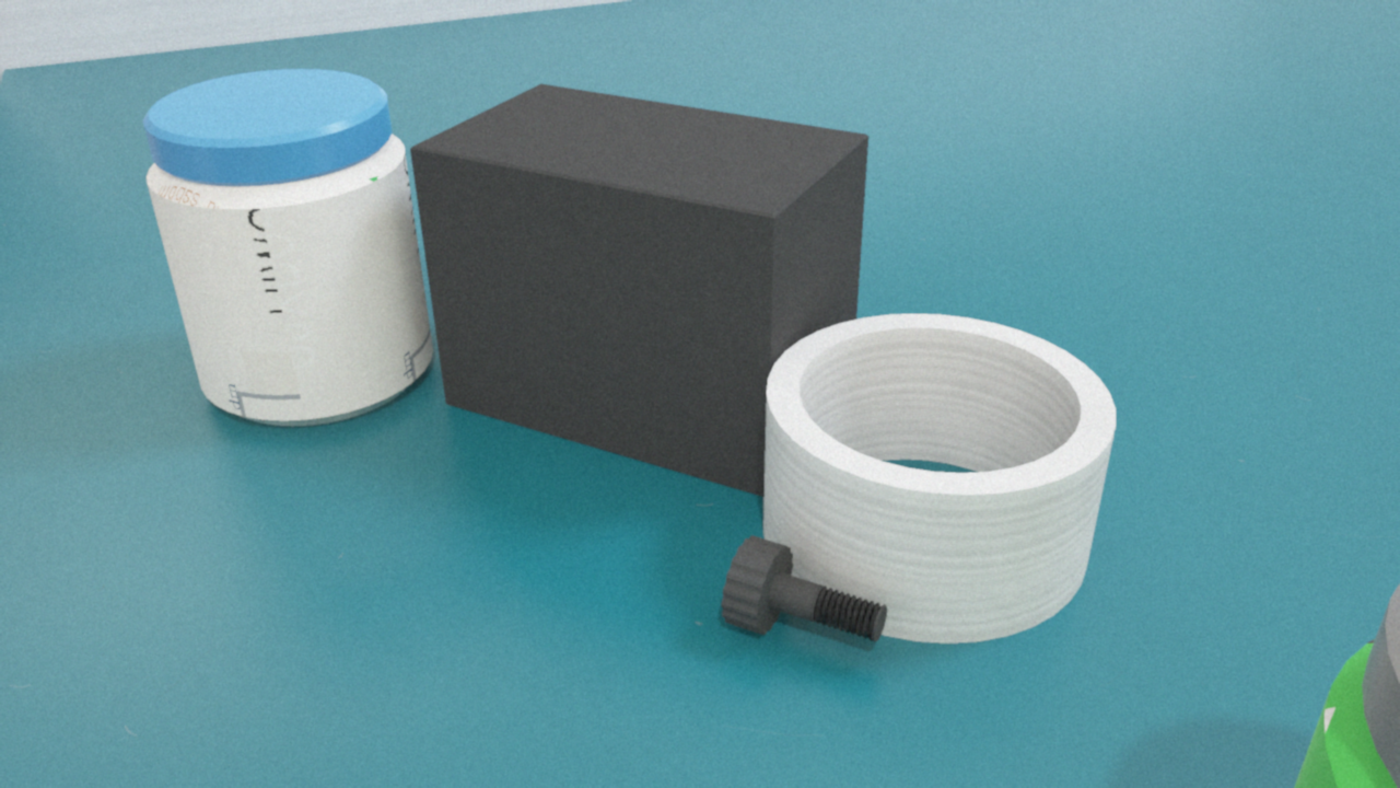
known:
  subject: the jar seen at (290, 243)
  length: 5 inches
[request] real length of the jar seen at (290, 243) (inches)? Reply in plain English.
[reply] According to the information above, 5 inches.
